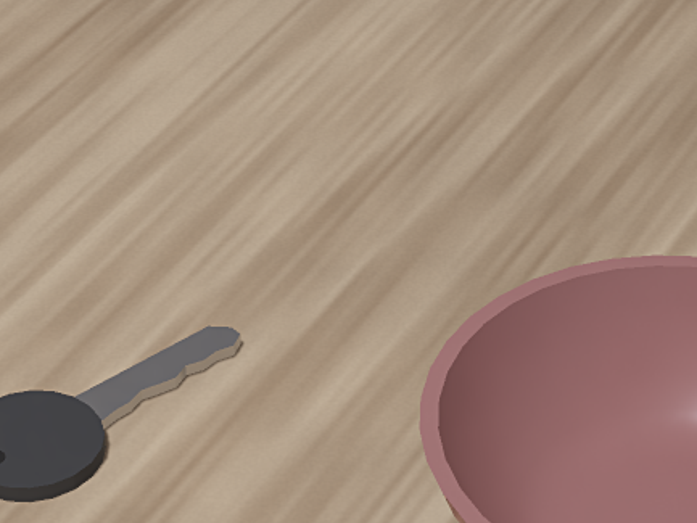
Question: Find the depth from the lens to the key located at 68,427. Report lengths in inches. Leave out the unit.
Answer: 17.2

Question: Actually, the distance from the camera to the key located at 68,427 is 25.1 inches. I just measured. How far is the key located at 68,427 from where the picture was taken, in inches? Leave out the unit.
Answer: 25.1

